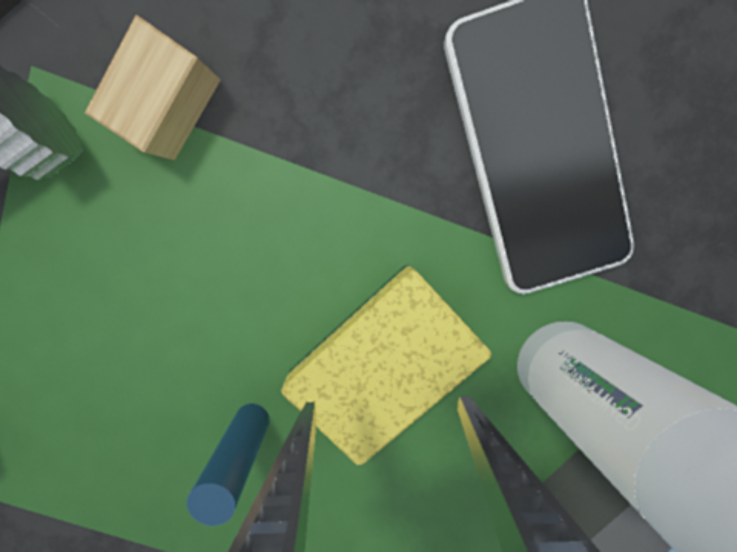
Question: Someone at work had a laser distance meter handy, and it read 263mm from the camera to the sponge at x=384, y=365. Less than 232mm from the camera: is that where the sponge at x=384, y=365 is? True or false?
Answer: False

